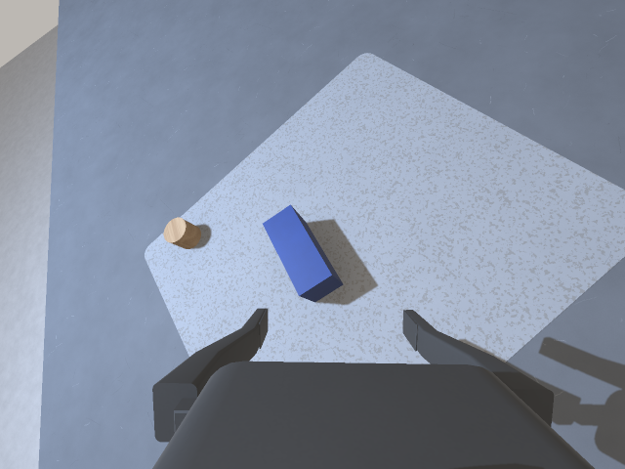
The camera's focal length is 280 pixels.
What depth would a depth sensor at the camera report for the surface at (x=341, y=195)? 33.3 centimeters
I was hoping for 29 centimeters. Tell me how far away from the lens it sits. 33.3 centimeters
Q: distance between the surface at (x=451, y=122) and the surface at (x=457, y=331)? 22.9 centimeters
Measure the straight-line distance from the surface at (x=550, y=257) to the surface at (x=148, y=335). 44.4 centimeters
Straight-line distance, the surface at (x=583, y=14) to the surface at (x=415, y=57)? 17.9 centimeters
